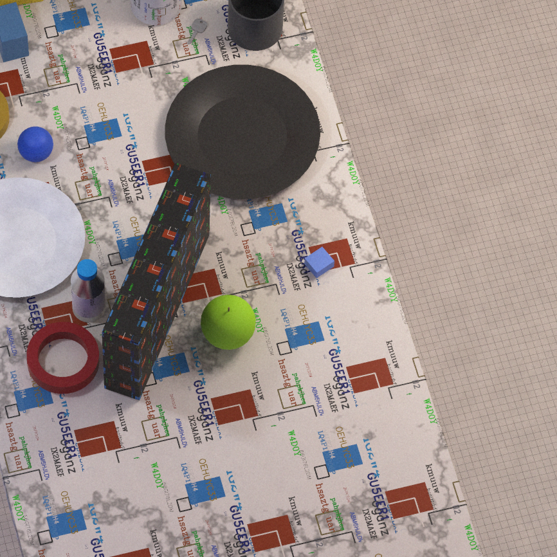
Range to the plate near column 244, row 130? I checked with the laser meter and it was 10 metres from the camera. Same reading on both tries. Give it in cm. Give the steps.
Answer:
Depth = 1000.0 cm, as given
No estimate is needed, so the answer is 1000.0 cm.
